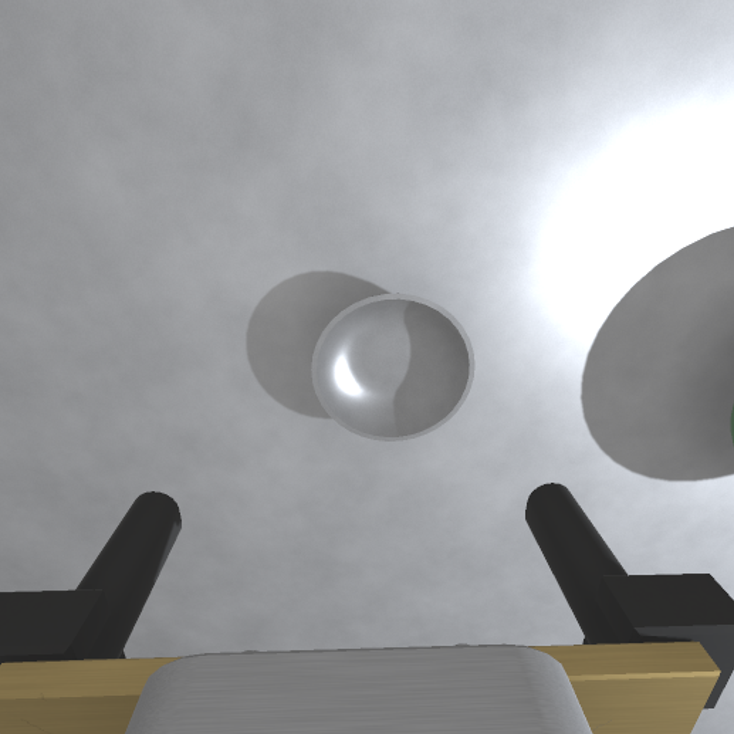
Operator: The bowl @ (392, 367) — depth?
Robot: 10.6 in
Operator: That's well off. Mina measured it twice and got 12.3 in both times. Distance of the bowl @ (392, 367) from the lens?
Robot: 12.3 in
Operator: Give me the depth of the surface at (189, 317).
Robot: 11.8 in
